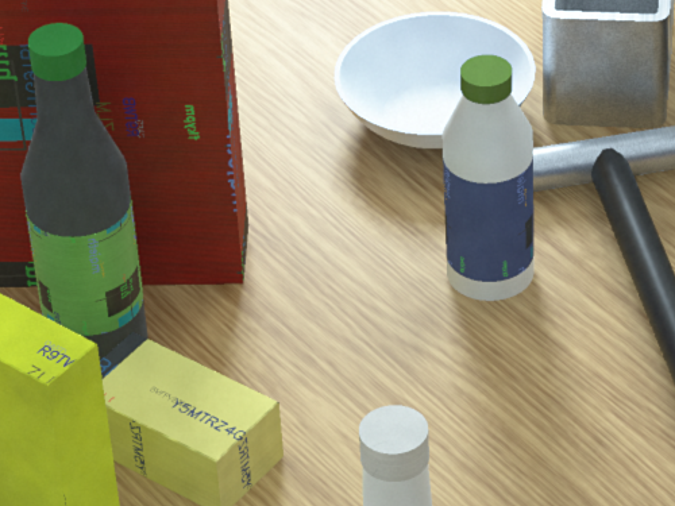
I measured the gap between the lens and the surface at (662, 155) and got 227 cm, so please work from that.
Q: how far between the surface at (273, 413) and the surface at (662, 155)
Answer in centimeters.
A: 41
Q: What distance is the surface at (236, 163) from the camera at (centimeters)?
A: 218
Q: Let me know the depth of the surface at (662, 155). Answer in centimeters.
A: 227
